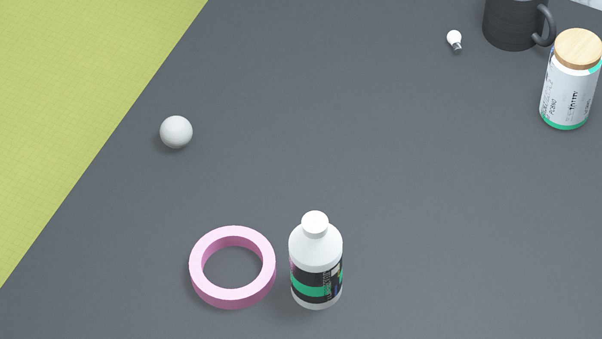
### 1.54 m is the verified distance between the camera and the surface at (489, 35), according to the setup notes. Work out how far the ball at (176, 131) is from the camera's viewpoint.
1.44 m from the camera.

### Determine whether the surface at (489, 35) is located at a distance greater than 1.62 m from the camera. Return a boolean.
False

